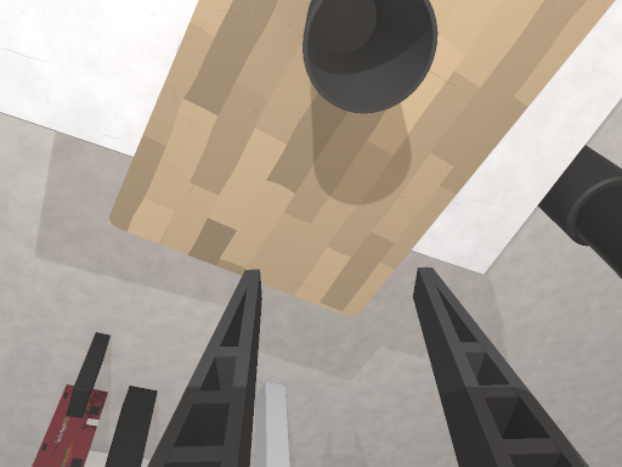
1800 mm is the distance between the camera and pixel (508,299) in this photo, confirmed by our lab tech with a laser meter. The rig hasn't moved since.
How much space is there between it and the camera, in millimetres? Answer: 1800 mm
